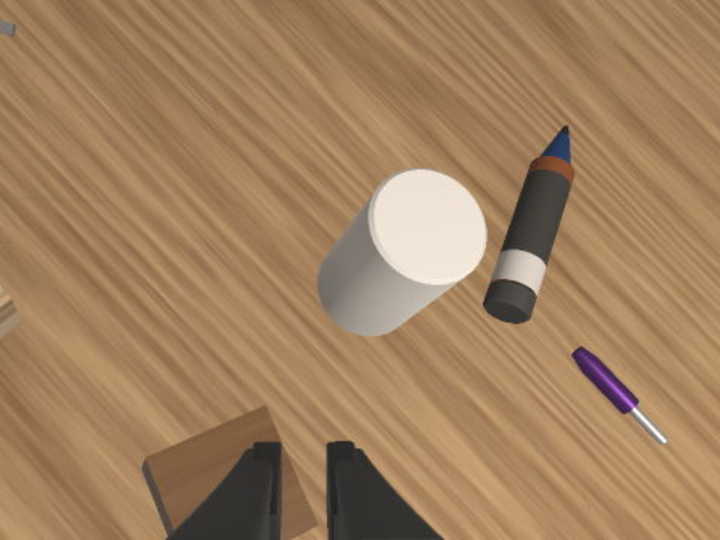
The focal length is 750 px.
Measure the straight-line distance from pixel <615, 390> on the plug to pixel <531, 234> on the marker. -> That's roughly 6.6 cm.
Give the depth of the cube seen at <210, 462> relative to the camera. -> That's 20.4 cm.
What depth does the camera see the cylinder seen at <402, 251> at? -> Estimated at 21.4 cm.
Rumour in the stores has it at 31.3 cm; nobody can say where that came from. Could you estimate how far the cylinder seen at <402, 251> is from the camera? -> It's 21.4 cm away.
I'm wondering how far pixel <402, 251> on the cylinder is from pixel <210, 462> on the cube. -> approx 8 cm
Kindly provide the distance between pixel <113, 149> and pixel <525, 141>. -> The distance is about 16.9 cm.
